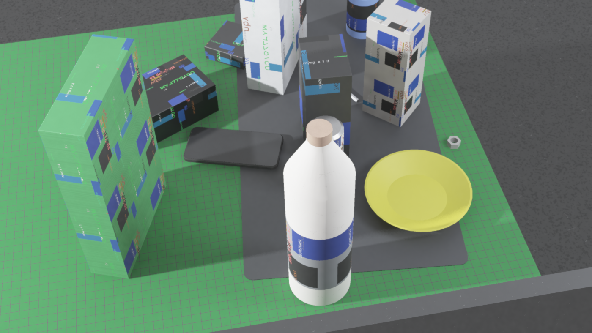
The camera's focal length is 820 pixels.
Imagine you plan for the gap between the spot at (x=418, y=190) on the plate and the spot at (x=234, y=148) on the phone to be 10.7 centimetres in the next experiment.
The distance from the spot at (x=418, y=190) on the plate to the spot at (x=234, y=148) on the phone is 30.6 centimetres.
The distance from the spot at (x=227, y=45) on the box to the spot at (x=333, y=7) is 24.3 centimetres.
